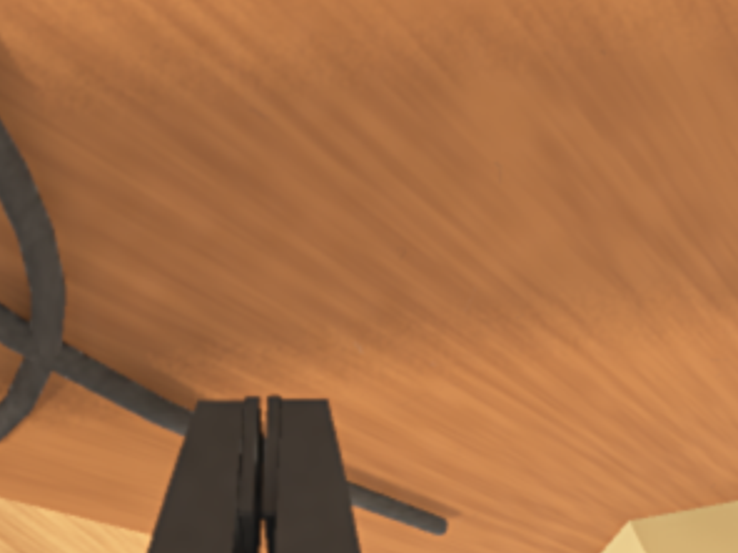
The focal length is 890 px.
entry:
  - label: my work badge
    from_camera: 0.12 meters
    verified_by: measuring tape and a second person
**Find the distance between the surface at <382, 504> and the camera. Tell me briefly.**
The camera sees the surface at <382, 504> at a depth of 0.24 meters.

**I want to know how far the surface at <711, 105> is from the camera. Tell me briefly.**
The distance from the camera to the surface at <711, 105> is 0.16 meters.

